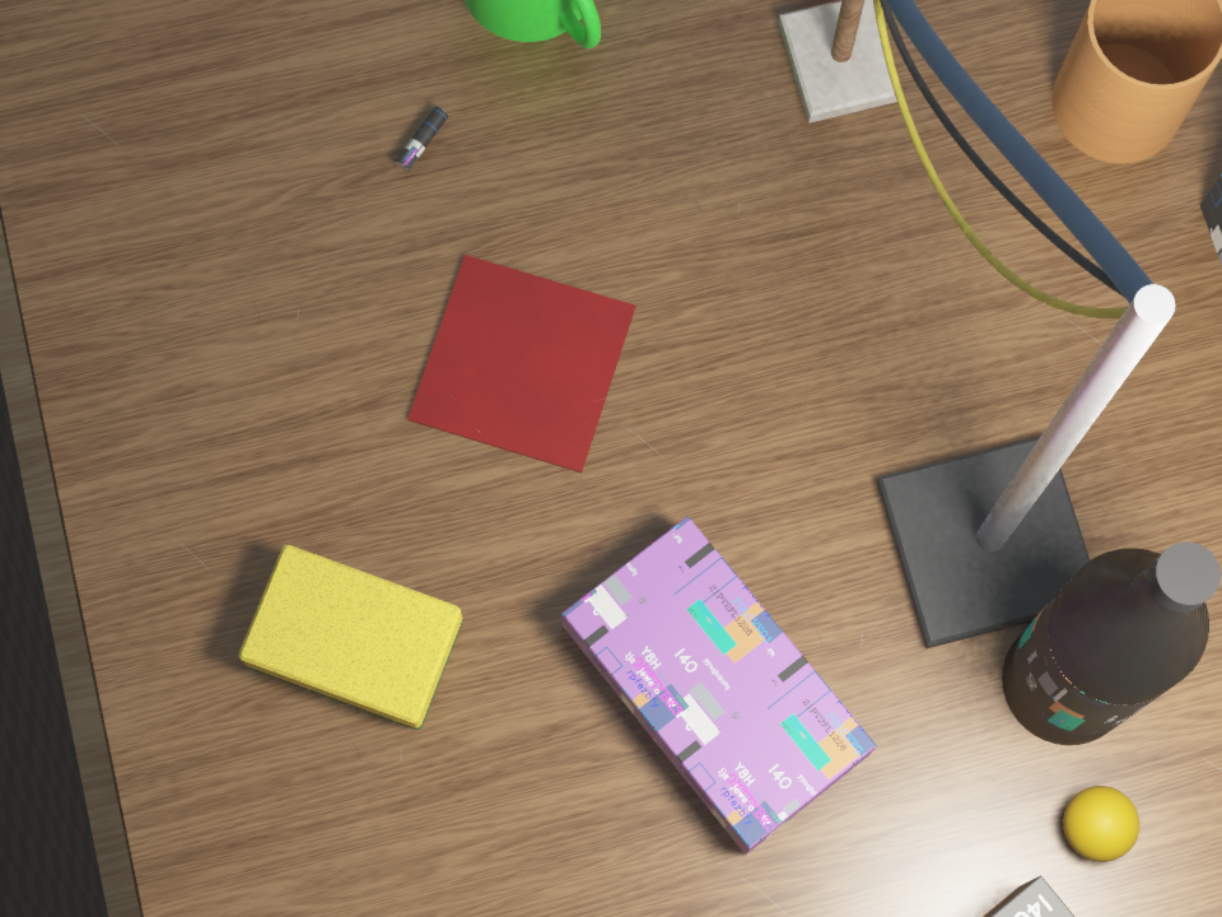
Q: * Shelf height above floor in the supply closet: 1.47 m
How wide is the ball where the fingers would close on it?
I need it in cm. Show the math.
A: Distance from the camera: about 134.8 cm
Opposite edges: (1063, 824), (1138, 824)
Size in the image = 1138 - 1063 = 75 px
Focal length: about 2390 px
Physical size = distance from the camera * size in the image / focal length = 134.8 * 75 / 2390 = 4.2 cm
